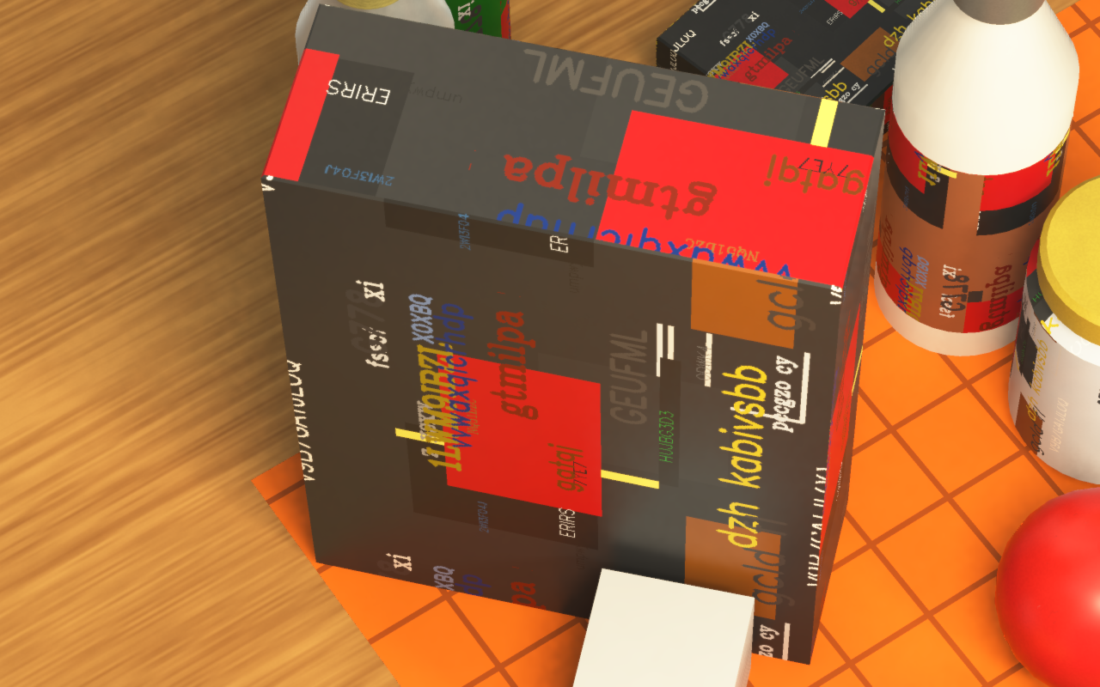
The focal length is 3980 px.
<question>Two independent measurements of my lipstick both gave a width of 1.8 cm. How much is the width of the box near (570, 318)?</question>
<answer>I'd estimate 18.6 cm.</answer>
